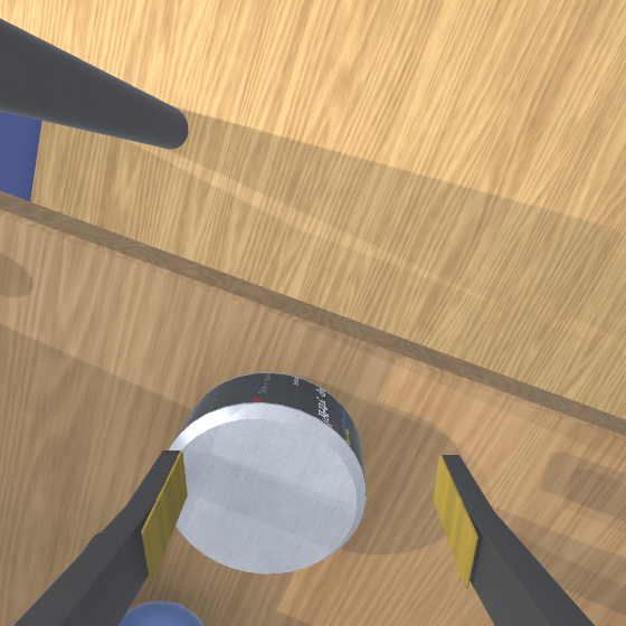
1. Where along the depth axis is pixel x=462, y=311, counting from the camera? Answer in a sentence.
I'd say 100 cm.
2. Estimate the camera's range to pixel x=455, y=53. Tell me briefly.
Approximately 83.2 cm.
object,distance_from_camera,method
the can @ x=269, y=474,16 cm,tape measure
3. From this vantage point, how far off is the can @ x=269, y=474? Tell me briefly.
16 cm, as you mentioned.
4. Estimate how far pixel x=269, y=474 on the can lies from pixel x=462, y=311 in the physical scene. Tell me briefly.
94.5 cm
